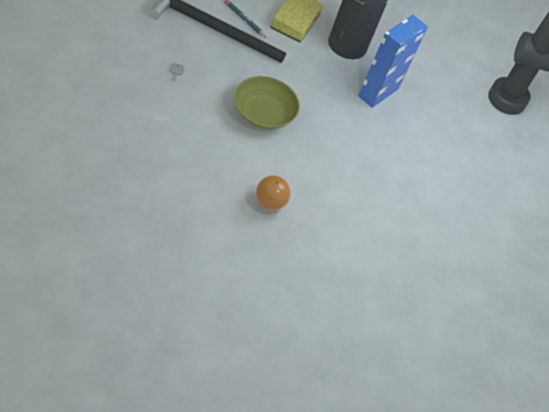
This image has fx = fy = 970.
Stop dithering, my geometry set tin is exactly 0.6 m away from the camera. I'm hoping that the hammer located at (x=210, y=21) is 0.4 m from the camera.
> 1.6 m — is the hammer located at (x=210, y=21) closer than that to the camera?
No.
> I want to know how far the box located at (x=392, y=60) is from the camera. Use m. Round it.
~1.9 m.
